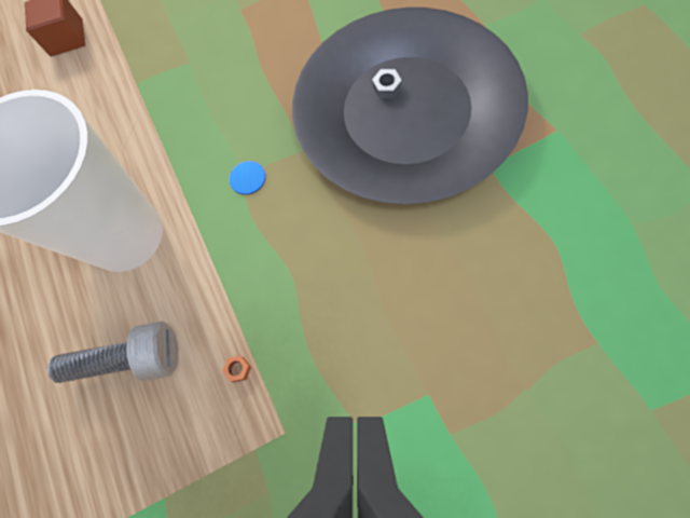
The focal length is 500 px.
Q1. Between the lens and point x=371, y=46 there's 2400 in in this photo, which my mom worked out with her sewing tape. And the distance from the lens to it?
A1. Roughly 13.1 in. The 2400 in figure must have the wrong number or unit.

